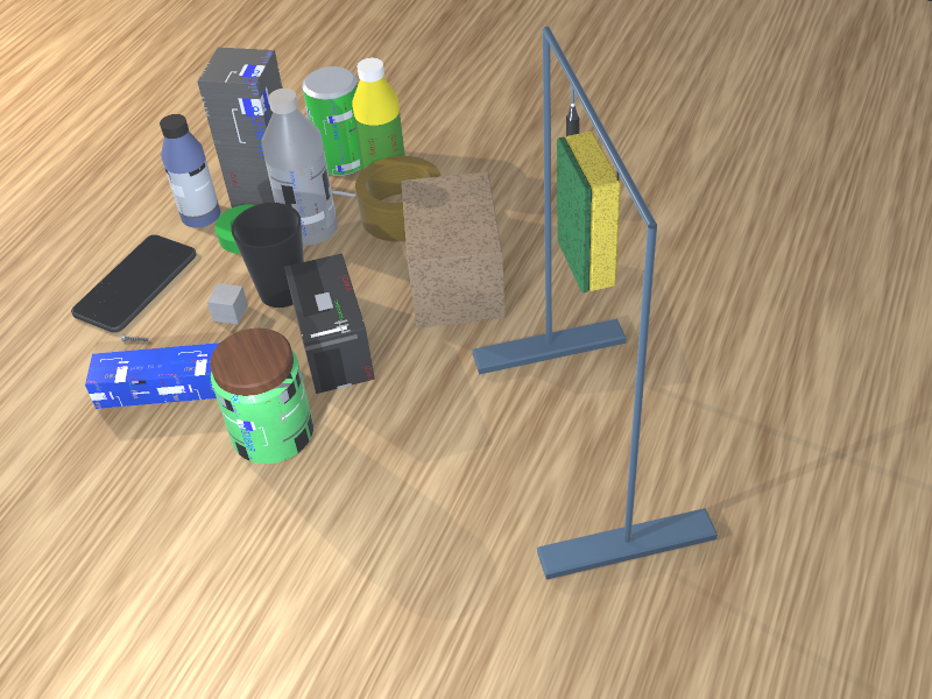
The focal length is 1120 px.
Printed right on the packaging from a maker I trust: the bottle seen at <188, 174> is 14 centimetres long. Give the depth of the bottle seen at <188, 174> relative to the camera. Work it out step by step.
True span = 14.0 cm, as given
Endpoints: (170, 114), (204, 226)
Apparent span = √((204 - 170)² + (226 - 114)²) = 117 px
Distance = focal length × true span / apparent span = 1120 × 14.0 / 117 = 134.0 cm
